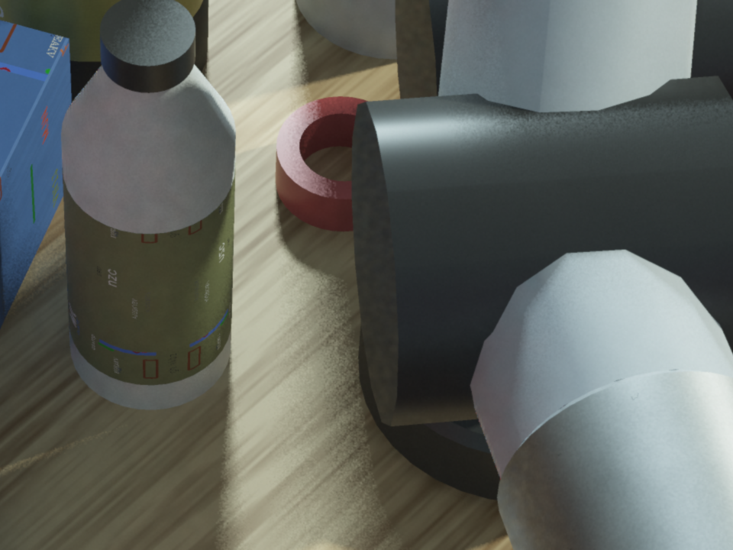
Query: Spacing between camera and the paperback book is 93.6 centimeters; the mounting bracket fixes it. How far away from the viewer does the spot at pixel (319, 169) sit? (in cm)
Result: 121.7 centimeters
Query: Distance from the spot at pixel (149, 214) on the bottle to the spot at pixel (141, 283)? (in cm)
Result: 3.7 centimeters
